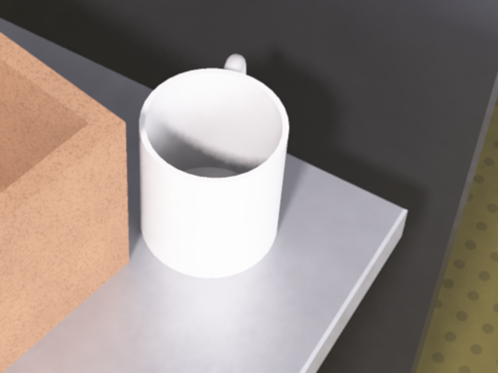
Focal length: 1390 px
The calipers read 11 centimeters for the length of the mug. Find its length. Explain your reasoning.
Real size = 11.0 cm (from the question)
So the length is 11.0 cm.
